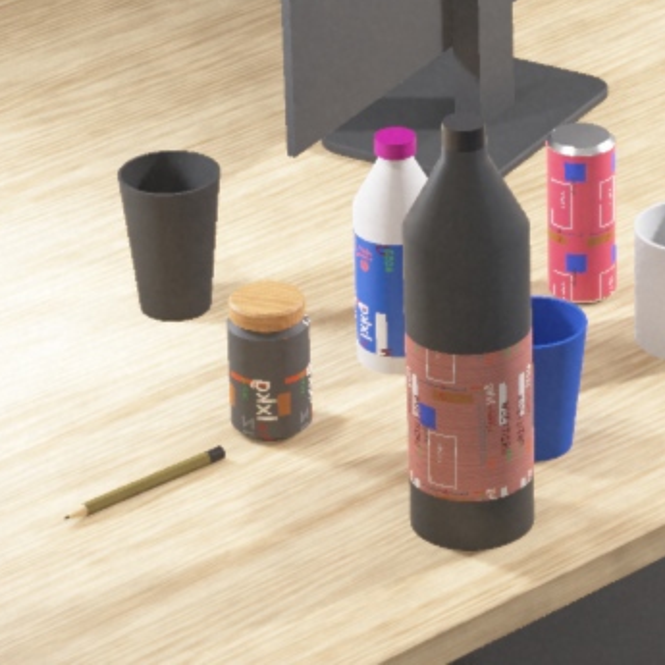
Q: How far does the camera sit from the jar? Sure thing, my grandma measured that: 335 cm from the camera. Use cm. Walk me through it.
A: Depth = 335.0 cm (given)
So the depth is 335.0 cm.
